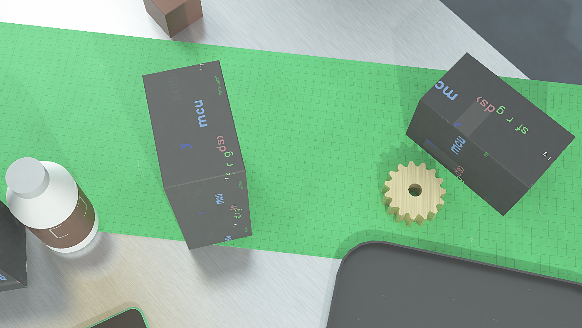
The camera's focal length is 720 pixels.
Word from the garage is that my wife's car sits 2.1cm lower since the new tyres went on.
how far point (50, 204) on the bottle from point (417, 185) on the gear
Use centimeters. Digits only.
32.7
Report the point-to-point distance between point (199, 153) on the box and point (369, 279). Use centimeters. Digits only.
22.4
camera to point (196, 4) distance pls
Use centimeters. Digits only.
73.8
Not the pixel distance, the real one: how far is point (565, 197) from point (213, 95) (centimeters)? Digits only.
36.9
